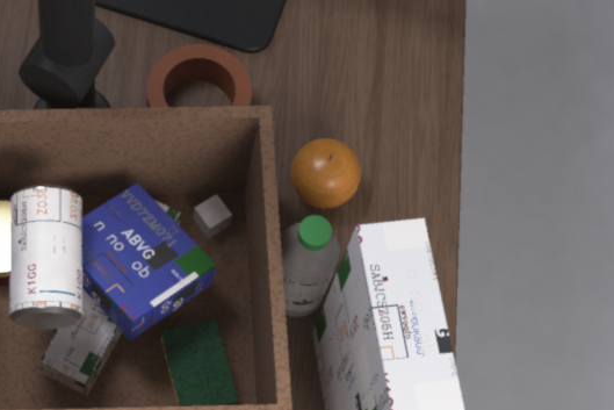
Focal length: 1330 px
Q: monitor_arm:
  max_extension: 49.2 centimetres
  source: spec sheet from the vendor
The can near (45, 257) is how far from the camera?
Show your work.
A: Actual size ≈ 13.0 cm
Opposite edges: (45, 185), (45, 328)
Size in pixels = 328 - 185 = 143 px
Depth = focal length * actual size / size in pixels = 1330 * 13.0 / 143 = 120.9 cm
